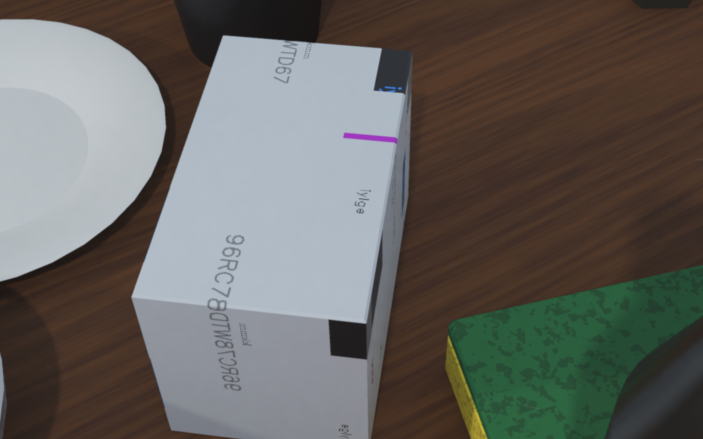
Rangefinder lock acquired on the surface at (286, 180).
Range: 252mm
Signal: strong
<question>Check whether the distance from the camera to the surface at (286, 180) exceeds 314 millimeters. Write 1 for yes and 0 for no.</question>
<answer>0</answer>
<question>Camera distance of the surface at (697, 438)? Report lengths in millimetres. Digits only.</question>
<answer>140</answer>
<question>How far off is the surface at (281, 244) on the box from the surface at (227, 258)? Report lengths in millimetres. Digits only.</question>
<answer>12</answer>
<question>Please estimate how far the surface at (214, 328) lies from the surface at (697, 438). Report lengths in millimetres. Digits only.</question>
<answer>122</answer>
